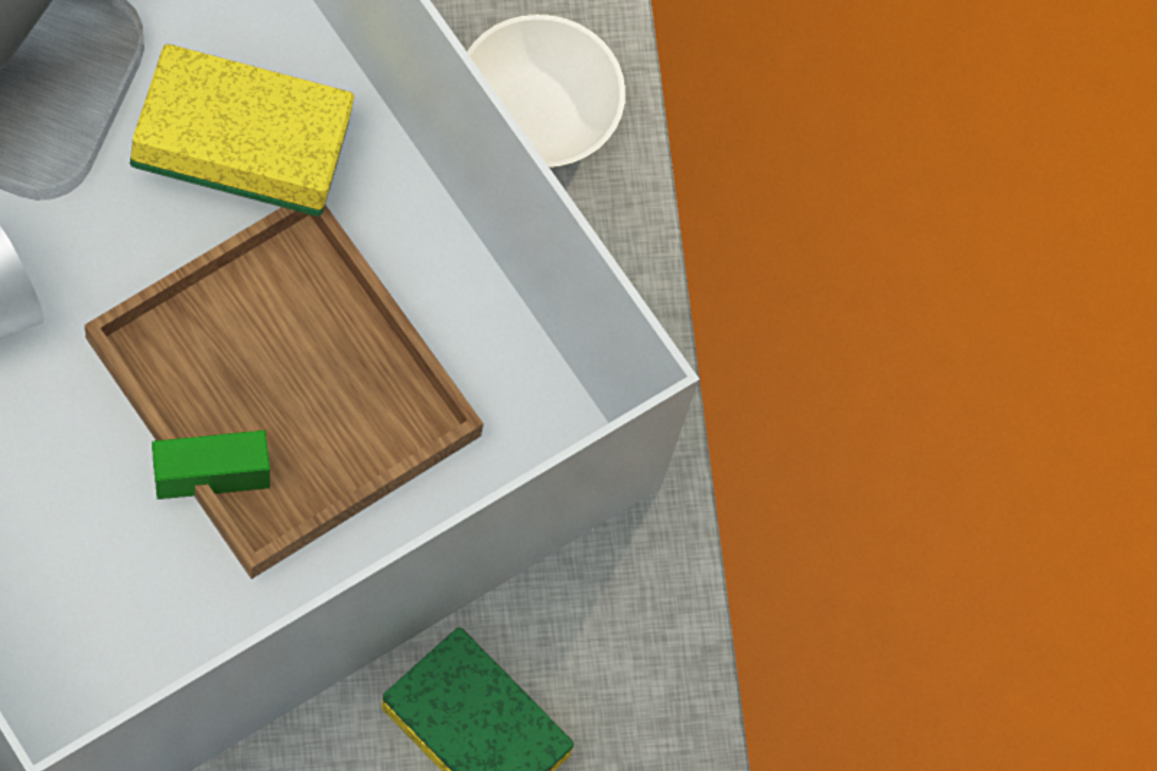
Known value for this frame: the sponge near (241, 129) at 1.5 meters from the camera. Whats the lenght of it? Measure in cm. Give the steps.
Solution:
Distance = 150.0 cm (as stated)
Opposite edges: (144, 104), (338, 155)
Span in the image = sqrt((338 - 144)^2 + (155 - 104)^2) = 201 px
Focal length: about 3400 px
Physical span = distance * span in the image / focal length = 150.0 * 201 / 3400 = 8.9 cm
